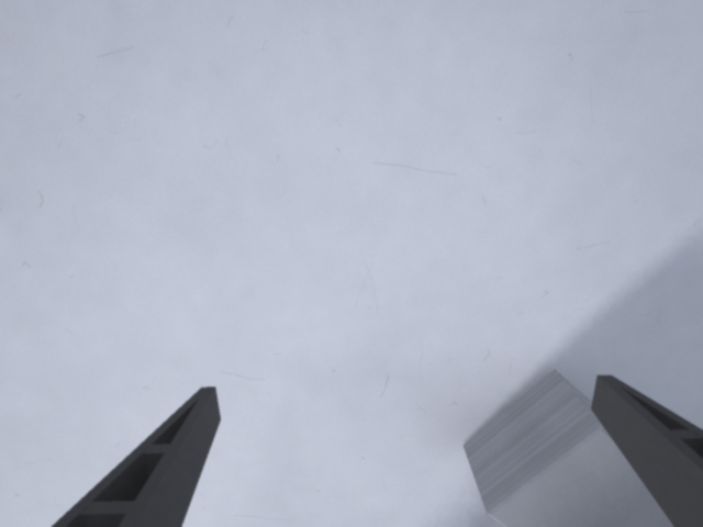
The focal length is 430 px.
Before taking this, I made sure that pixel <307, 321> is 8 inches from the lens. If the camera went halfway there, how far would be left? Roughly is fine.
That would be 4 inches.
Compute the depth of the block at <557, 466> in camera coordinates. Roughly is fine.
7 inches from the camera.
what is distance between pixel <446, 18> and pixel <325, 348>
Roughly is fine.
6 inches
